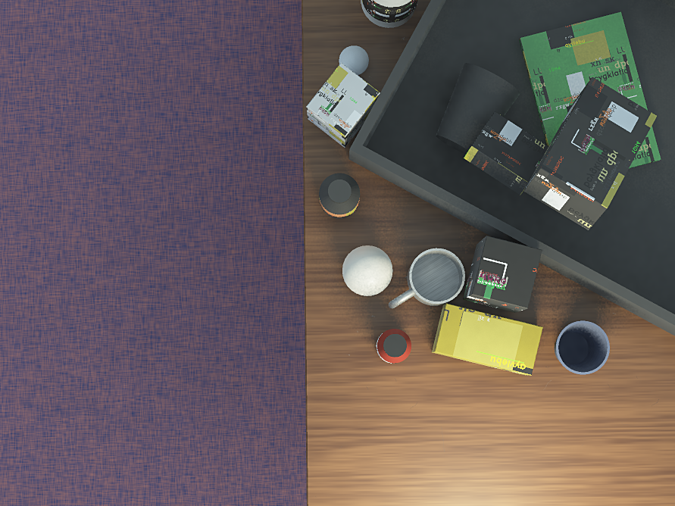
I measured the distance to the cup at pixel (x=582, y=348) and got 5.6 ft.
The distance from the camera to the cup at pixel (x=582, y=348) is 5.6 ft.
